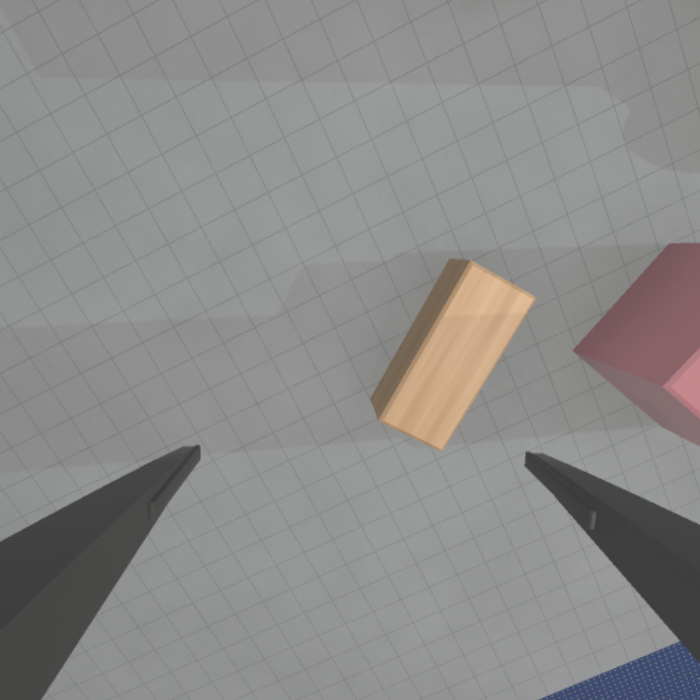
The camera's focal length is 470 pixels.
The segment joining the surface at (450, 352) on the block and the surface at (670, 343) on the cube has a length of 7.3 centimeters.
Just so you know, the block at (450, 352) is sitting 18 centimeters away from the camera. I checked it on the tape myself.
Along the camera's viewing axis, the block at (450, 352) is 18 centimeters out.
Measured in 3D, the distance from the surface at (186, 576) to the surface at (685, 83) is 31.1 centimeters.
